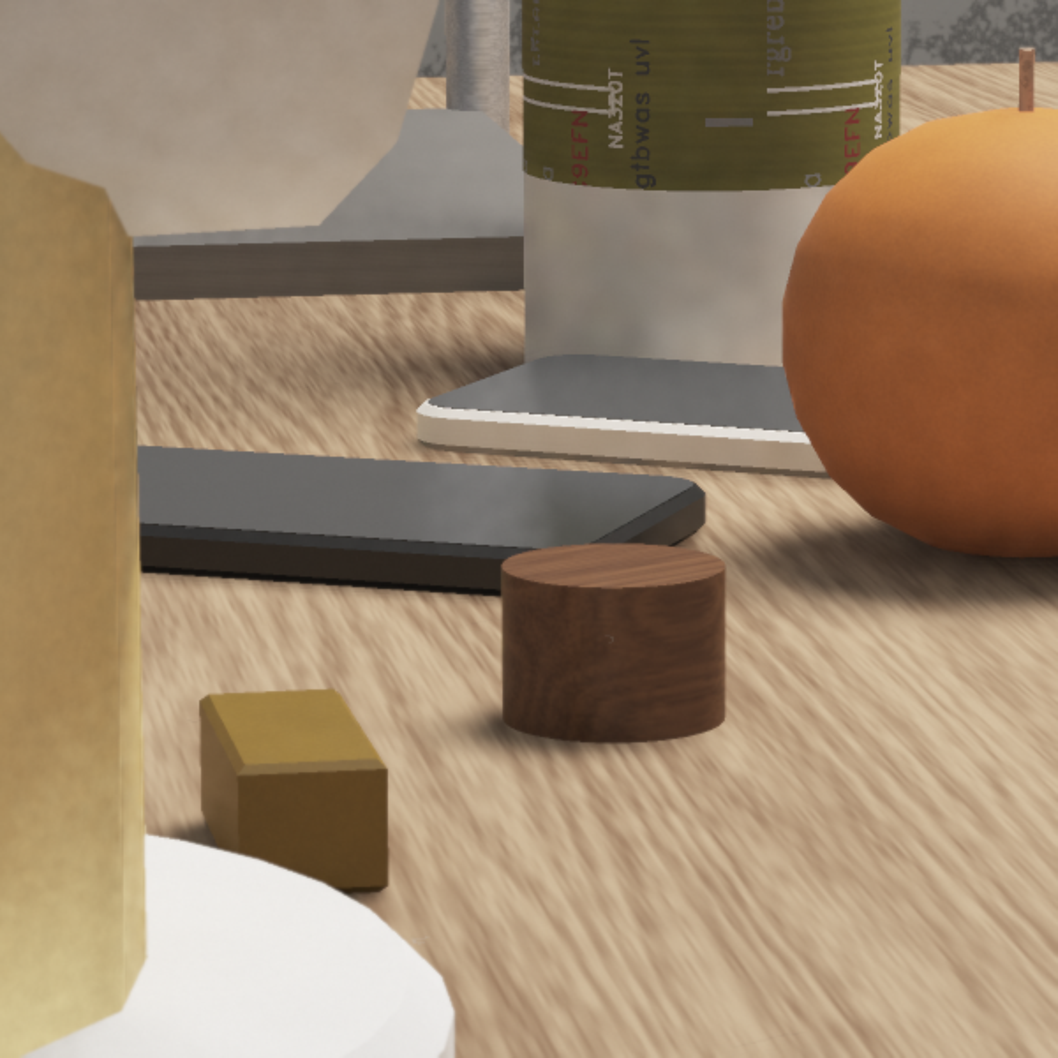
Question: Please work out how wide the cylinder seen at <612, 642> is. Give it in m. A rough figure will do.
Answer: 0.03 m.

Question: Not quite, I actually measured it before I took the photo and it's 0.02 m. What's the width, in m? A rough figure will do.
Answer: 0.02 m.

